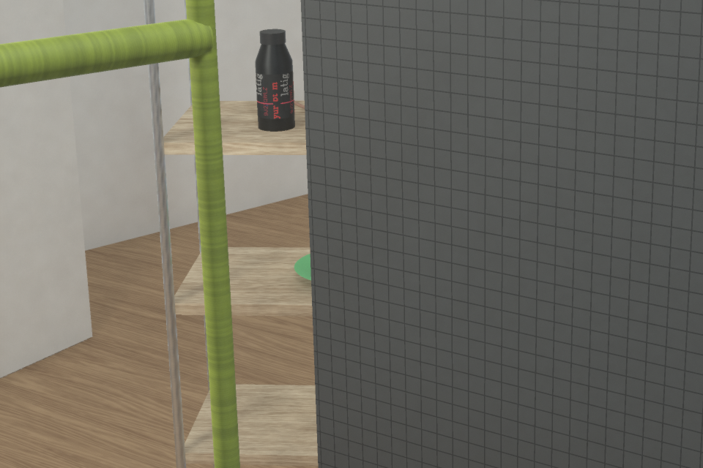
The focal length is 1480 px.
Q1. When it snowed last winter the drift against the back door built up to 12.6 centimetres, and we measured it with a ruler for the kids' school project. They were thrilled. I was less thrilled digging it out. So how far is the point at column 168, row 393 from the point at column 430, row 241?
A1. Measured in 3D, the distance from the point at column 168, row 393 to the point at column 430, row 241 is 223.2 centimetres.

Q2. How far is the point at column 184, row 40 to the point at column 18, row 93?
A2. Going straight from the point at column 184, row 40 to the point at column 18, row 93 covers 256.1 centimetres.

